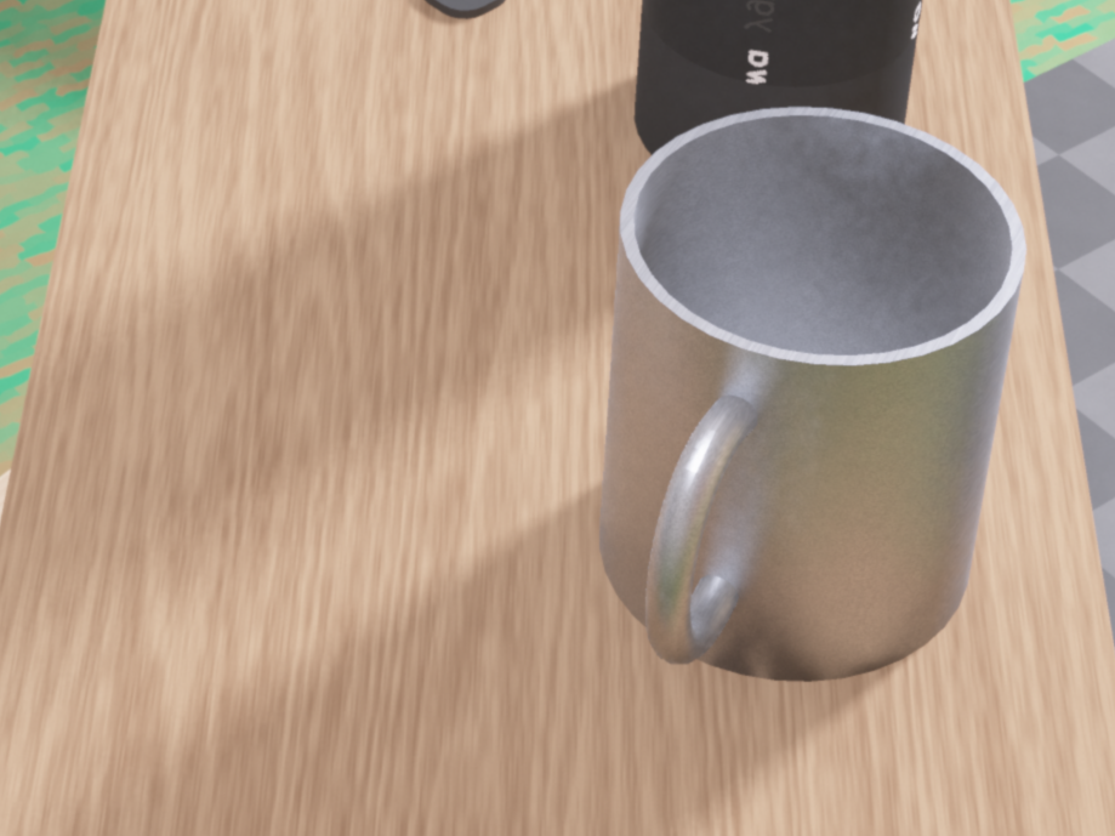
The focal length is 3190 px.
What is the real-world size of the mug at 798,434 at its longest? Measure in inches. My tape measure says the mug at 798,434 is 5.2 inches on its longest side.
5.2 inches
